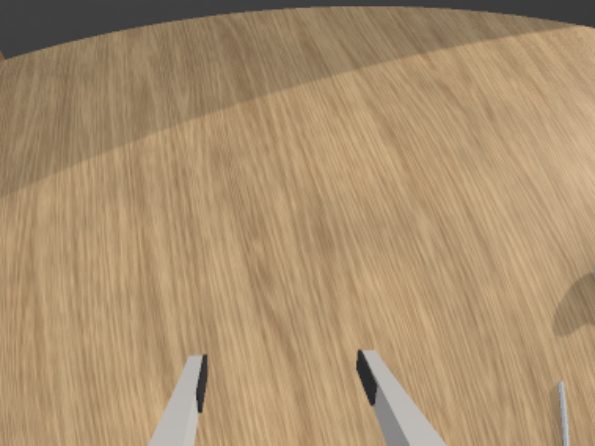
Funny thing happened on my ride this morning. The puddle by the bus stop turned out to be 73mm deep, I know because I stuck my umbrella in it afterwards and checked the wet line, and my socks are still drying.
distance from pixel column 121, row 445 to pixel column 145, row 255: 107mm
